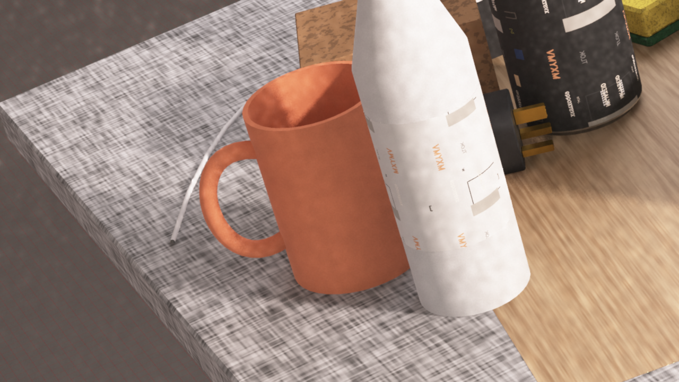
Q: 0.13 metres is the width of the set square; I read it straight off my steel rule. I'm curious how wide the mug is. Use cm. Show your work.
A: Depth ≈ 126.5 cm
Edges: (203, 215), (379, 165)
Apparent span = √((379 - 203)² + (215 - 165)²) = 183 px
Focal length ≈ 2370 px
Actual span = depth · apparent span / focal length = 126.5 · 183 / 2370 = 9.8 cm
